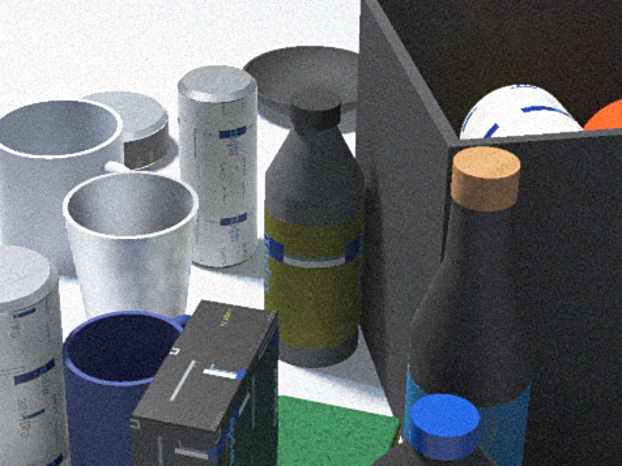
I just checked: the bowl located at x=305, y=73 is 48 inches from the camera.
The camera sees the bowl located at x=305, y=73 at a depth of 48 inches.
